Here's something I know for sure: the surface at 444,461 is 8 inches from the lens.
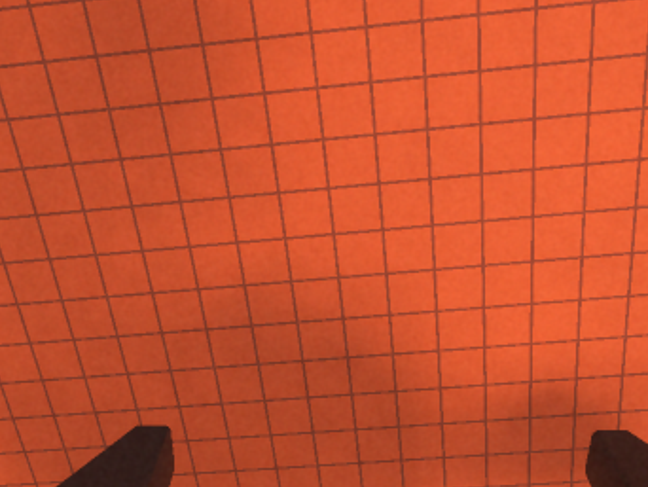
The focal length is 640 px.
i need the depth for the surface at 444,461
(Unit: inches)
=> 8 inches
